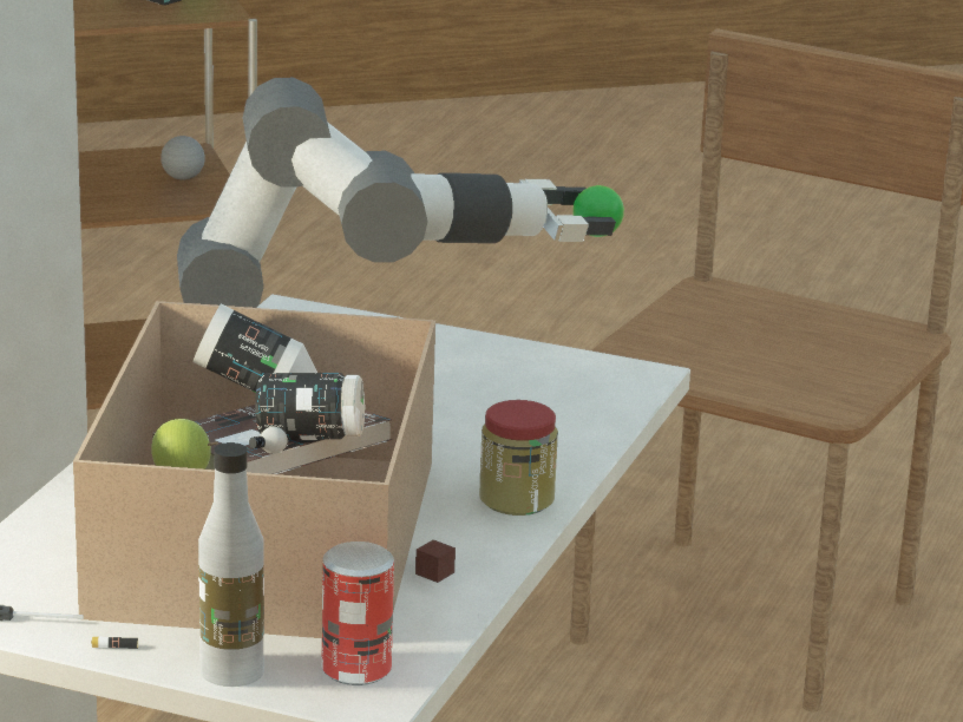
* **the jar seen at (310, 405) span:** 0.11m.
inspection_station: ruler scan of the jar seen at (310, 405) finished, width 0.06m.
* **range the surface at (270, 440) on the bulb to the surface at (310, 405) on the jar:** 0.05m.
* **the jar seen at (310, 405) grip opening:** 0.06m.
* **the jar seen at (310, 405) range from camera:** 2.58m.
